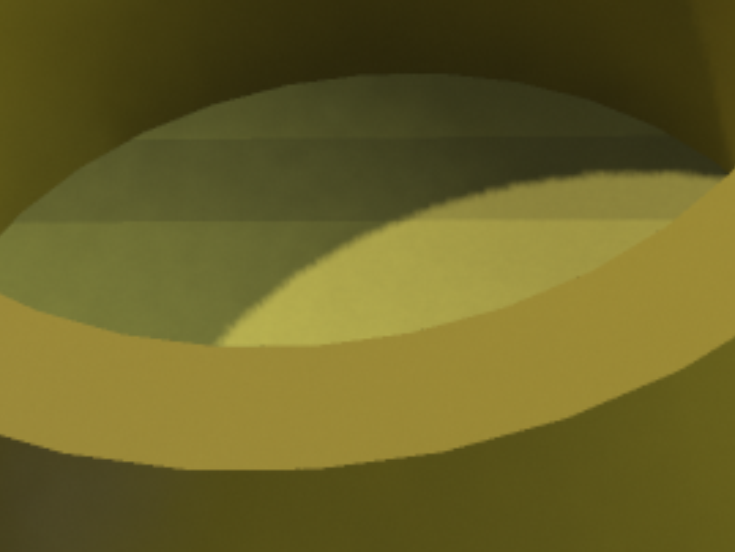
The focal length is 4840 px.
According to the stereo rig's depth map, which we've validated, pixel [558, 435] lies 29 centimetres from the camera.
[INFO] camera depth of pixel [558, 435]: 29 centimetres
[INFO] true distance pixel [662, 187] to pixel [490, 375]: 7 centimetres
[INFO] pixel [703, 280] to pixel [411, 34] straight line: 8 centimetres
